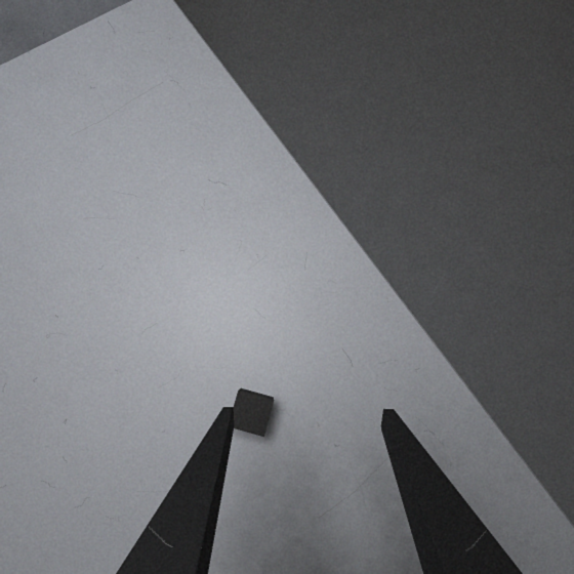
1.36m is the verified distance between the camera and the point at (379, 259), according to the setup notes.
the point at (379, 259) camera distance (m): 1.36
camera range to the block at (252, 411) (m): 0.3
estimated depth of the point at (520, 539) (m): 0.31
